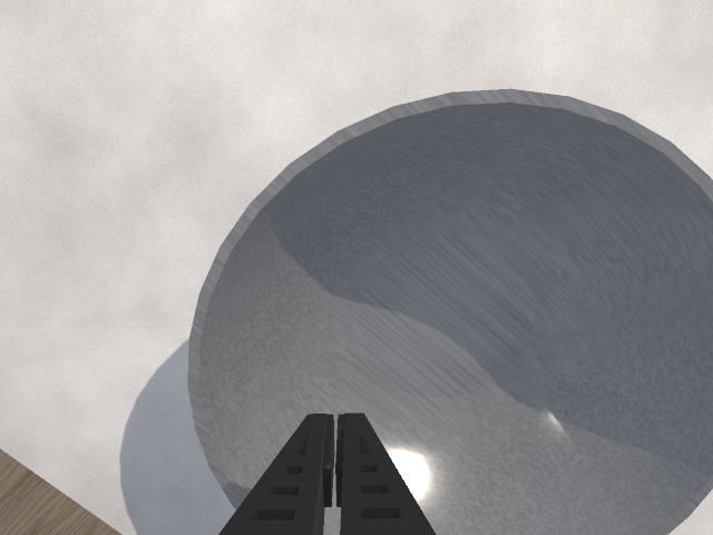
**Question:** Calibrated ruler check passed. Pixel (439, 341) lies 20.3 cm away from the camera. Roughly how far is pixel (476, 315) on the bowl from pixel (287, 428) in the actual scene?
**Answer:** approx. 8.5 cm

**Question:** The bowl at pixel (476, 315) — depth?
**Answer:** approx. 20 cm

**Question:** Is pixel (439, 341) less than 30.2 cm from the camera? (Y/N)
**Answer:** Y

